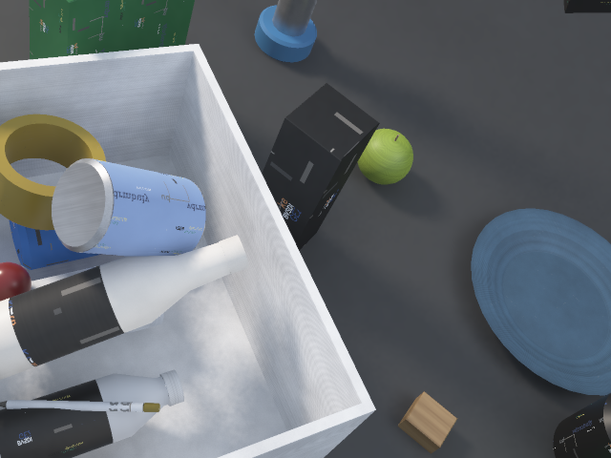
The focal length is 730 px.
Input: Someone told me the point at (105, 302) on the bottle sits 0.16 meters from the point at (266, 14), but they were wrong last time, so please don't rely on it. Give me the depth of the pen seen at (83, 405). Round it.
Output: 0.61 meters
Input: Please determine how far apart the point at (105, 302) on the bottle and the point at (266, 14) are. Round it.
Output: 0.55 meters
